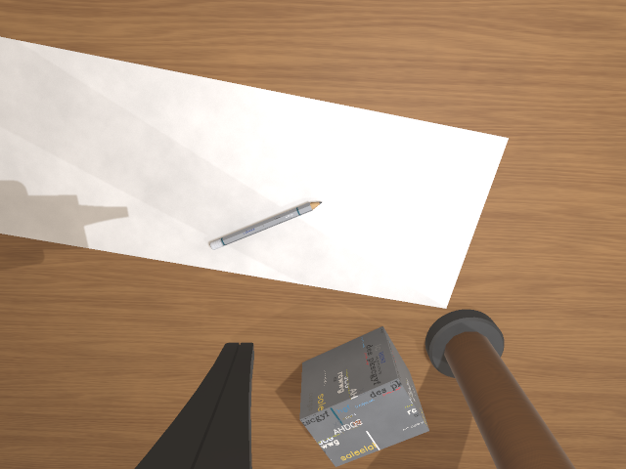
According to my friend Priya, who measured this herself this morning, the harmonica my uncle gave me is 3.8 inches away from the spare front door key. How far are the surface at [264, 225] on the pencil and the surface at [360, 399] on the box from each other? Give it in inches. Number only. 8.2
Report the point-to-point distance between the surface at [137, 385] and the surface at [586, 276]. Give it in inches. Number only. 22.6
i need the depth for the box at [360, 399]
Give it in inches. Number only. 15.1
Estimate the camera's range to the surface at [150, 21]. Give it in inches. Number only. 13.5
